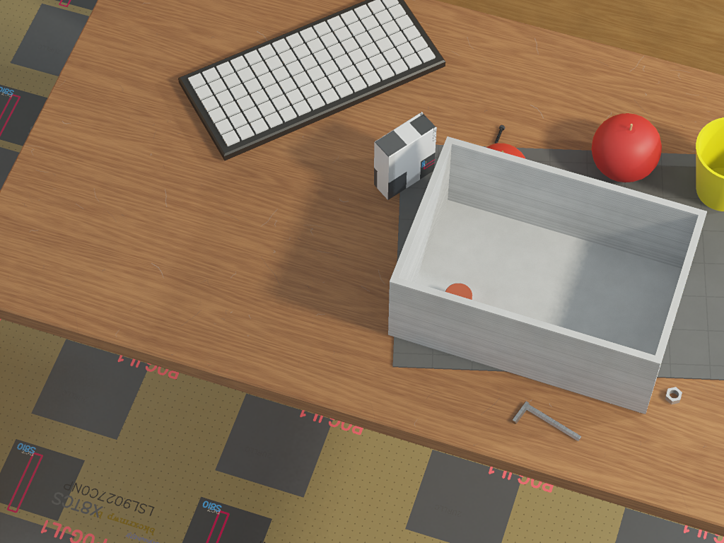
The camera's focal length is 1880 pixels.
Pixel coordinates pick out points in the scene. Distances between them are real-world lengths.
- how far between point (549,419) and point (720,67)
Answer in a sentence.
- The direct distance between point (549,419) and point (720,67) works out to 0.77 m.
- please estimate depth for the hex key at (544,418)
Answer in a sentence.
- The camera is separated from the hex key at (544,418) by 2.06 m.
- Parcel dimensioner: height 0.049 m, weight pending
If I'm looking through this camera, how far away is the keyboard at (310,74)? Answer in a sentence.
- The keyboard at (310,74) has a depth from the camera of 2.28 m.
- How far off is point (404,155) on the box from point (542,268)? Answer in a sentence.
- The 3D distance between point (404,155) on the box and point (542,268) comes to 0.2 m.
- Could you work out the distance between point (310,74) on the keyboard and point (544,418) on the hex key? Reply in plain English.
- Straight-line distance, point (310,74) on the keyboard to point (544,418) on the hex key: 0.53 m.
